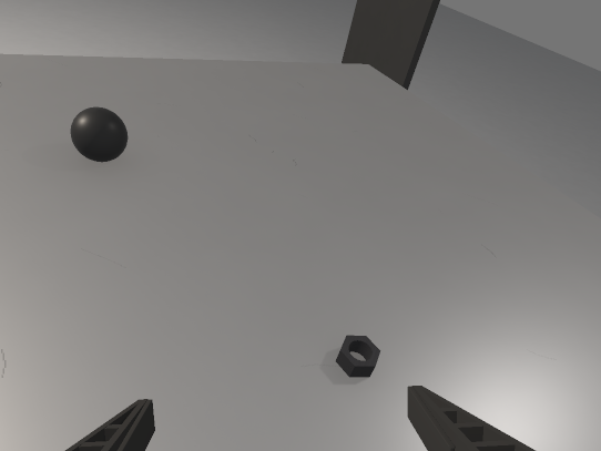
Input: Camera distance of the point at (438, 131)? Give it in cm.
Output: ~51.6 cm
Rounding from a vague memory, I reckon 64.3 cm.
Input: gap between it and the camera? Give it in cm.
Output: ~51.6 cm
